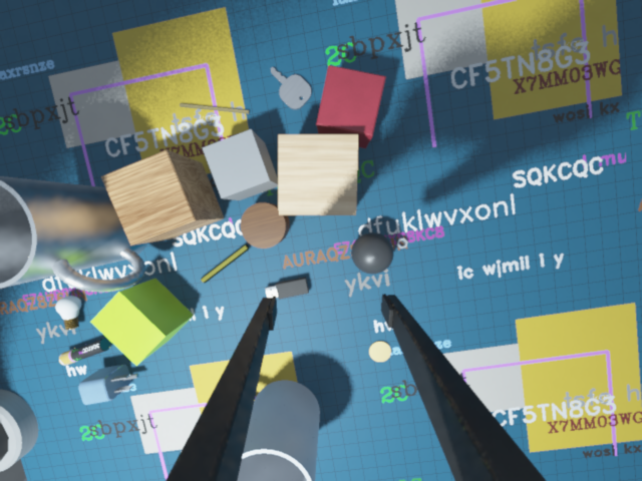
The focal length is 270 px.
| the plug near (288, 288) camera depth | 28 centimetres |
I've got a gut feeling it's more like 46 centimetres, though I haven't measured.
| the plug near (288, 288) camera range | 28 centimetres |
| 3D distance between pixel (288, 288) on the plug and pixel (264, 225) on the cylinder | 7 centimetres |
